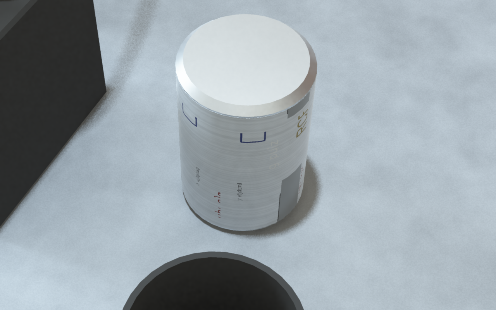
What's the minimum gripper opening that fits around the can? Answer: 7.1 cm
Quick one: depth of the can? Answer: 44.7 cm
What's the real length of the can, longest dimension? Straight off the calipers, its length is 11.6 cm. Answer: 11.6 cm
